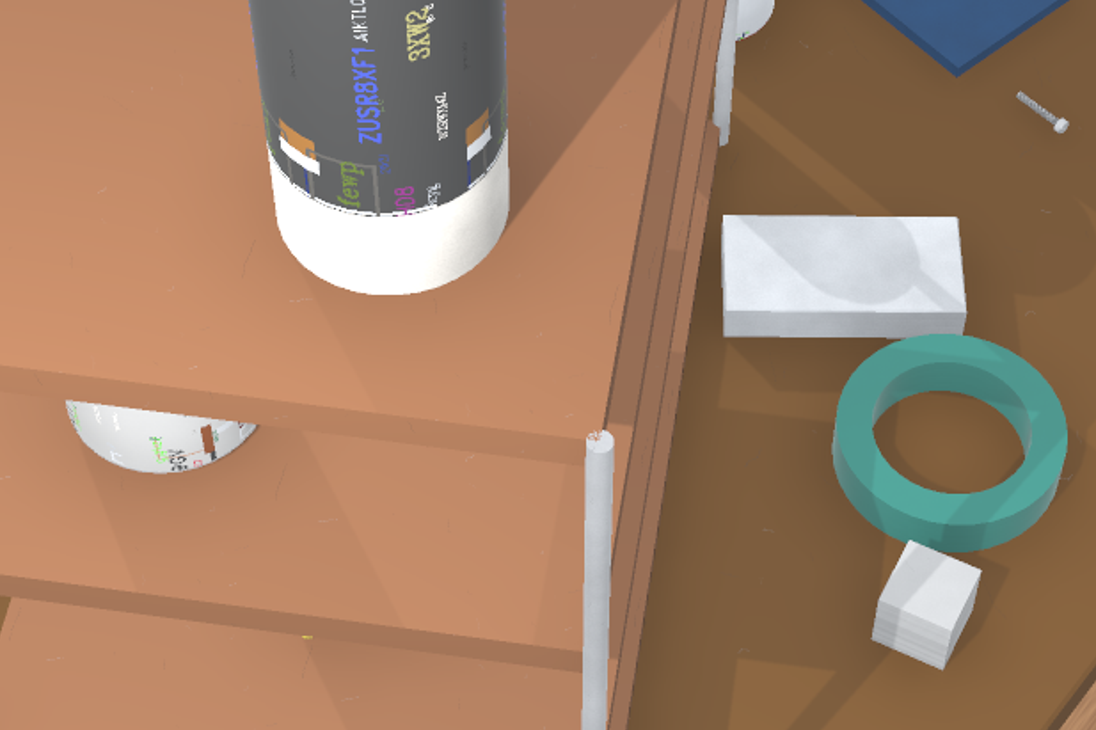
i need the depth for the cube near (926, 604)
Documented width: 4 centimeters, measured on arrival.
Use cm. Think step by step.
Physical size = 4.0 cm (as stated)
Edges: (884, 586), (966, 622)
Size in pixels = sqrt((966 - 884)^2 + (622 - 586)^2) = 90 px
Focal length ≈ 2790 px
Depth = focal length * physical size / size in pixels = 2790 * 4.0 / 90 = 124.0 cm
